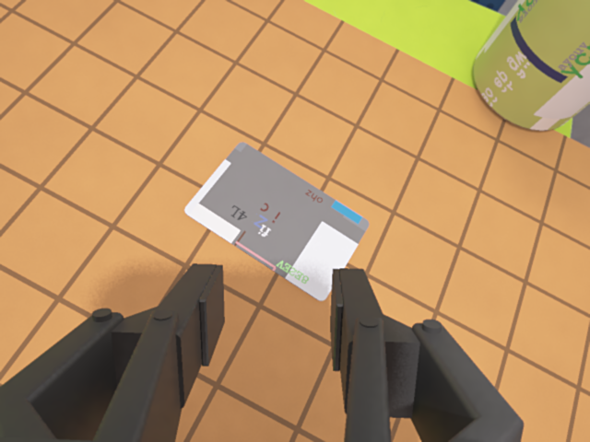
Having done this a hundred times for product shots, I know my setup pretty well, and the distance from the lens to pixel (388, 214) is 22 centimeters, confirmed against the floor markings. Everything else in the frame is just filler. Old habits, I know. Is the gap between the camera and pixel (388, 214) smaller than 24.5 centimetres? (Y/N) Y
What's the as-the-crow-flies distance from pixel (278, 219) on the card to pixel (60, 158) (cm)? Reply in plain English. A straight line from pixel (278, 219) on the card to pixel (60, 158) would be 9.9 centimetres long.
